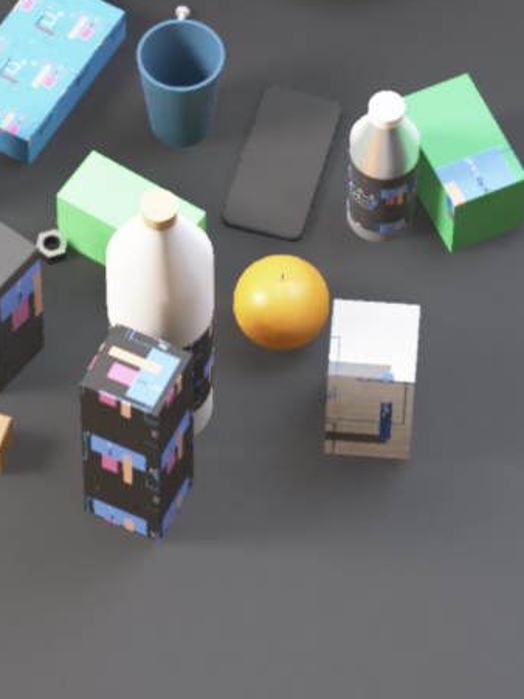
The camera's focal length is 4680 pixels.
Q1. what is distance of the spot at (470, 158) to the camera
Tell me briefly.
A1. Roughly 4.11 m from the viewpoint.

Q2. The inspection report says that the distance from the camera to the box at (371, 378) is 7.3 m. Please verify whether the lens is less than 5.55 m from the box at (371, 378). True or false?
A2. False

